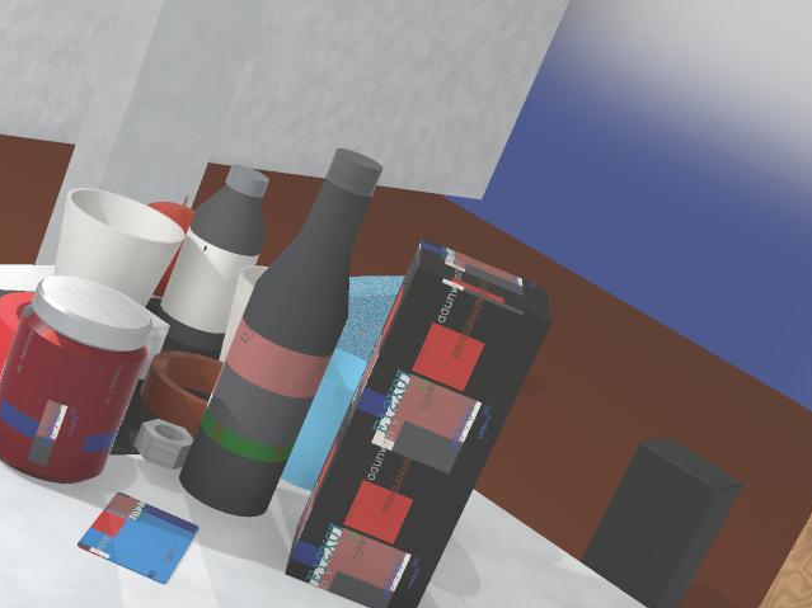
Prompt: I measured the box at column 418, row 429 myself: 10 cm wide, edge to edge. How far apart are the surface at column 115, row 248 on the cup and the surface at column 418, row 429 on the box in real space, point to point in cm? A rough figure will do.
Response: About 39 cm

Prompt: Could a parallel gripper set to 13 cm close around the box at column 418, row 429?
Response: Yes

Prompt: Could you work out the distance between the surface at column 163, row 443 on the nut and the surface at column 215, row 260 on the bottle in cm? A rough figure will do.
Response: About 28 cm

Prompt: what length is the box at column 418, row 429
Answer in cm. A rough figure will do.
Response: About 25 cm

